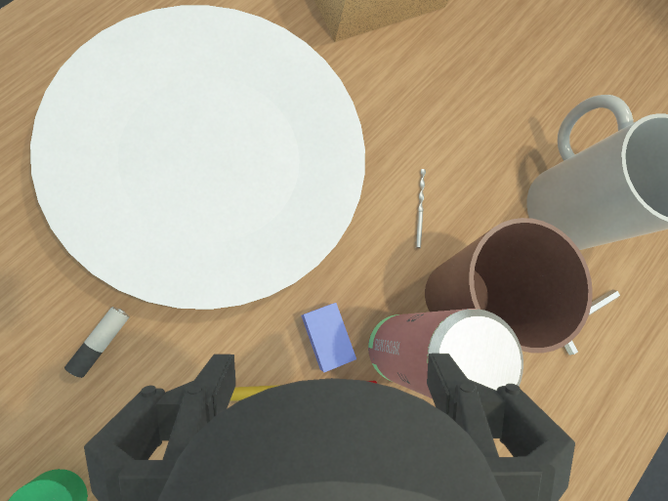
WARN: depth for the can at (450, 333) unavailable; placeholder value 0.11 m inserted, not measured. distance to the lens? 0.216 m
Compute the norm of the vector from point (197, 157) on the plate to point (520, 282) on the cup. 0.272 m
